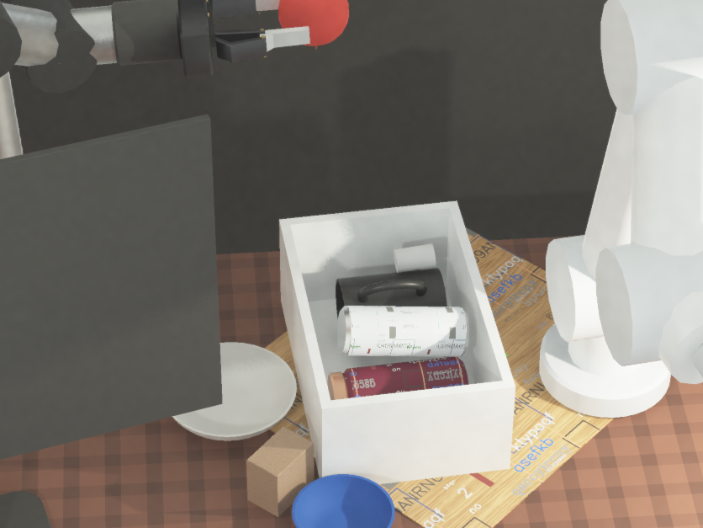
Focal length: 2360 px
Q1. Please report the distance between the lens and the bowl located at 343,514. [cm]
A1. I'd estimate 243 cm.

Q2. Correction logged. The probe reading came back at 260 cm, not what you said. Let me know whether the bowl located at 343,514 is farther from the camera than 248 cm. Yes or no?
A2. yes

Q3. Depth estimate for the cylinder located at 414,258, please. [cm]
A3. Depth: 277 cm.

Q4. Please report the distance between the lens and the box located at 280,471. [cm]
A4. That's 256 cm.

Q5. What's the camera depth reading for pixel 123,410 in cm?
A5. Depth: 246 cm.

